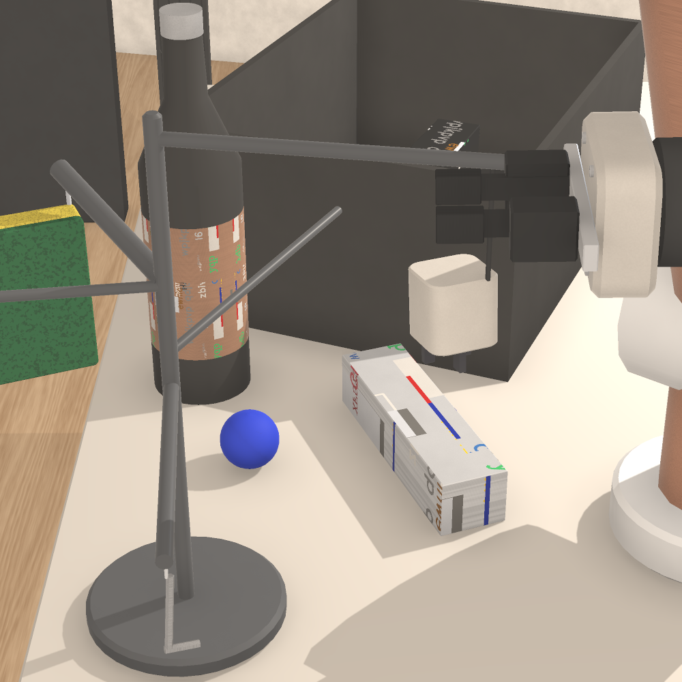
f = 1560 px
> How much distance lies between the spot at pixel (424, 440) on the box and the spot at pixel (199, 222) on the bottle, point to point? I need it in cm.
Approximately 22.6 cm
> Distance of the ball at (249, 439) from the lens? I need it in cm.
Approximately 109.7 cm
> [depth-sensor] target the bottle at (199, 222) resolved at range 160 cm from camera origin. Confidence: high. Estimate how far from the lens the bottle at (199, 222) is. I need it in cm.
160 cm
